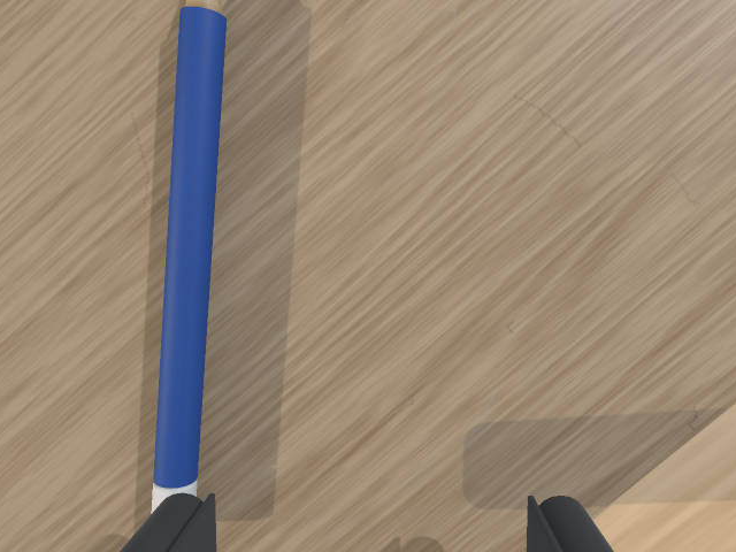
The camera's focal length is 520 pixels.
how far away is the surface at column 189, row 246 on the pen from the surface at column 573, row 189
89 mm

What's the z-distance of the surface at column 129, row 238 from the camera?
127 mm

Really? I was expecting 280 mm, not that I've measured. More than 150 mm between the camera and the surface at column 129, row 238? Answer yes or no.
no

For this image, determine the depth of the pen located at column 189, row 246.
117 mm

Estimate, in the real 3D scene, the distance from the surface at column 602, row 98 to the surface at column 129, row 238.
116 mm

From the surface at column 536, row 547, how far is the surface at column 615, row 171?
83 mm

